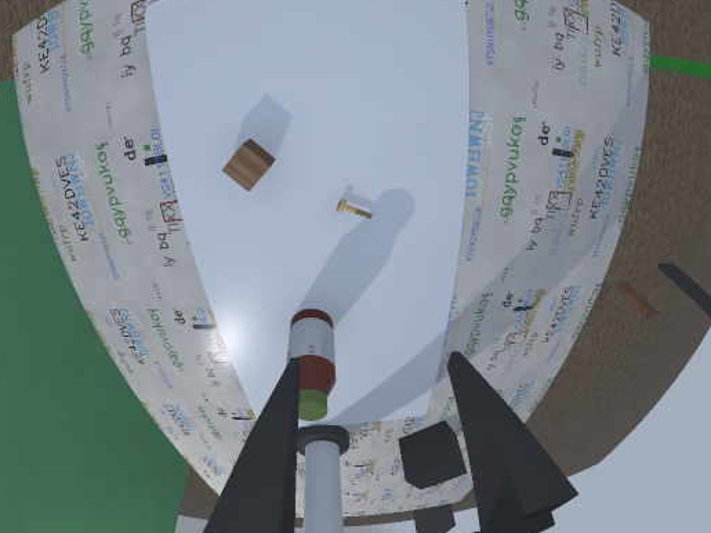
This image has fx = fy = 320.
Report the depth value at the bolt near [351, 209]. Roughly 10.5 inches.
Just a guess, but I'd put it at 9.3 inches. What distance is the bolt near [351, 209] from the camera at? 10.5 inches, roughly.
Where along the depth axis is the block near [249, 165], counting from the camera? About 8.7 inches from the camera.
